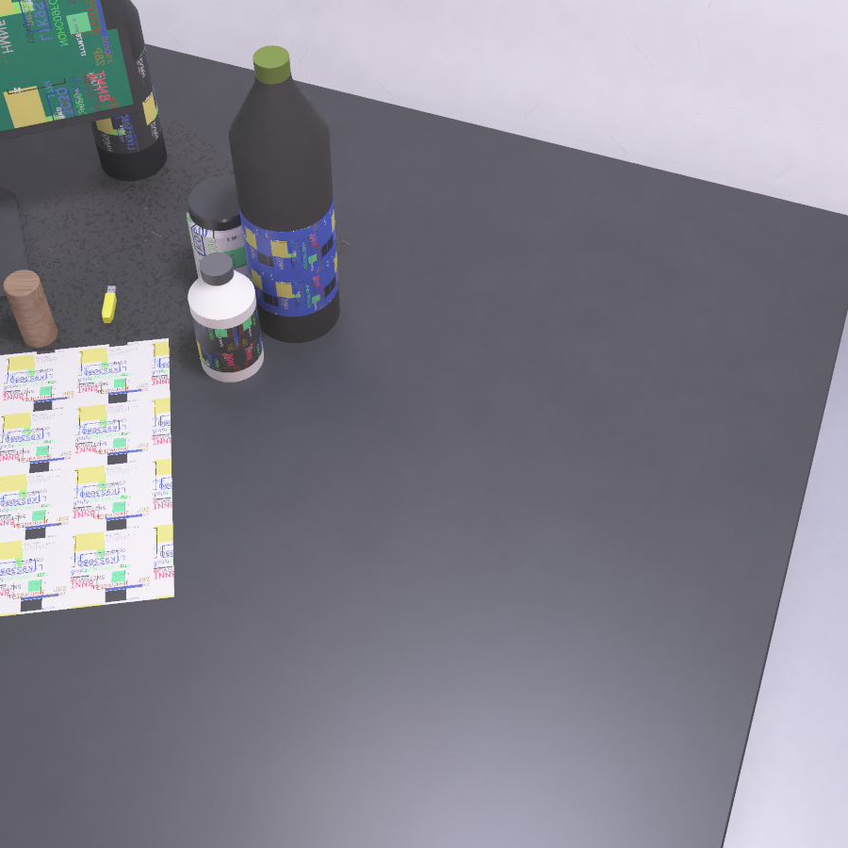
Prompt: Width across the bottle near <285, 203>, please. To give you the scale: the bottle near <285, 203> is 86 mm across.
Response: 86 mm

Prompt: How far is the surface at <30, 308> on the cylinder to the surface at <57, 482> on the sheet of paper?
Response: 182 mm

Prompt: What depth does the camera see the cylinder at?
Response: 1183 mm

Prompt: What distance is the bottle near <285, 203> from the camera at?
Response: 1071 mm

